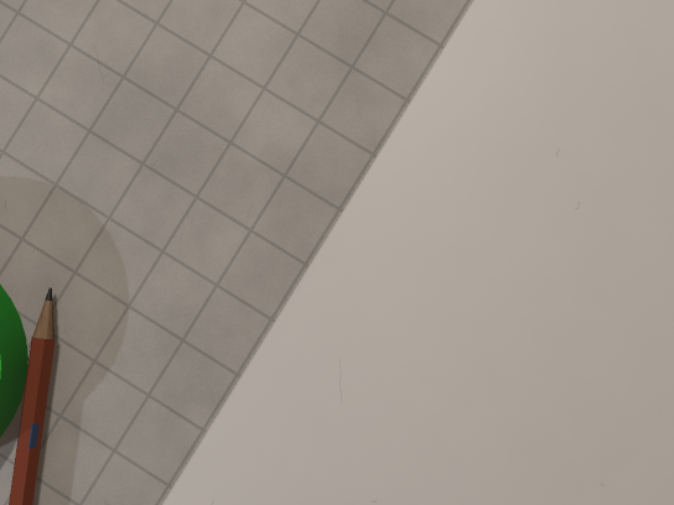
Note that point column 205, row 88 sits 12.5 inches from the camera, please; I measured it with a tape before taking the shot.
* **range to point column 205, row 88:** 12.5 inches.
